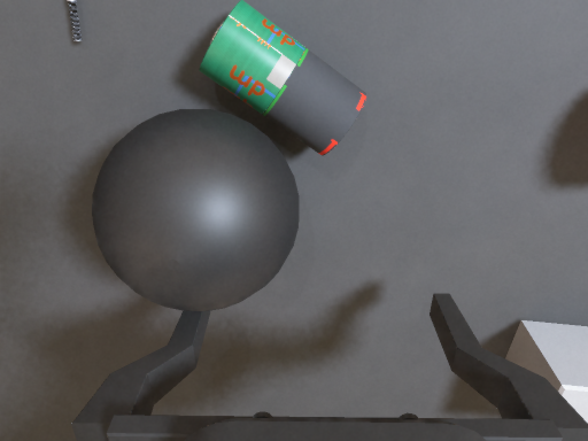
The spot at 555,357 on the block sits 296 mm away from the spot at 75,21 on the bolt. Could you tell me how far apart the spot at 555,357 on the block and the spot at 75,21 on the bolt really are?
296 mm.

